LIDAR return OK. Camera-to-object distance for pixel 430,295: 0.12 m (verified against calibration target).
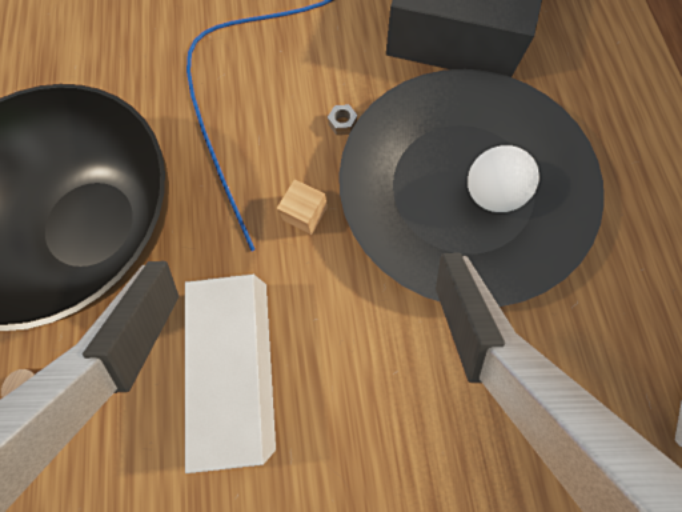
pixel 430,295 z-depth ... 0.12 m.
